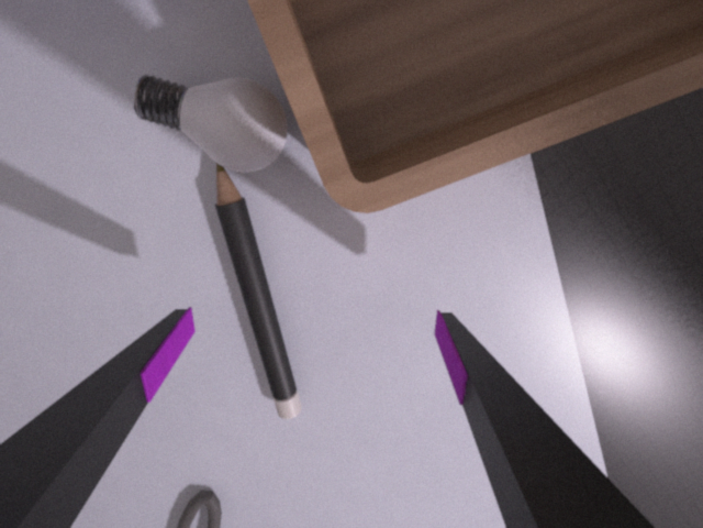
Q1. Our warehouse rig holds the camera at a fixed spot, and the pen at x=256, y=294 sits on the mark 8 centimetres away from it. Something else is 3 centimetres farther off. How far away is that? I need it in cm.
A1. 11 centimetres

